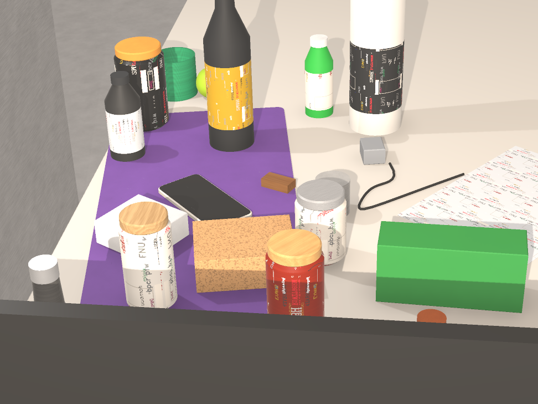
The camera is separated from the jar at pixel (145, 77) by 1.8 m.
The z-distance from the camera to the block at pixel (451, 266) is 1.32 m.
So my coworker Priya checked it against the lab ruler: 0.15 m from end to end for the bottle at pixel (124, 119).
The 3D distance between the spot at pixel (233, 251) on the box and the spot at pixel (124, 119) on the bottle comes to 0.41 m.
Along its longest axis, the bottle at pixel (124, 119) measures 0.15 m.
